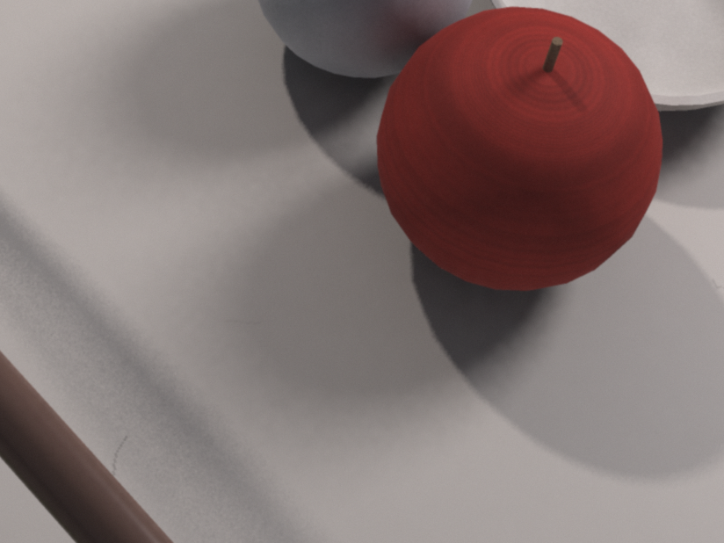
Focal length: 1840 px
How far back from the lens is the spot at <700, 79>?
51.9 centimetres
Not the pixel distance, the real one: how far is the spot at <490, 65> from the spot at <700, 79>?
10.6 centimetres
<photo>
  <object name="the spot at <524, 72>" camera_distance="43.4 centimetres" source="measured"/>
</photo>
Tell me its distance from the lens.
43.4 centimetres
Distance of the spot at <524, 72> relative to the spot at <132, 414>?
12.5 centimetres
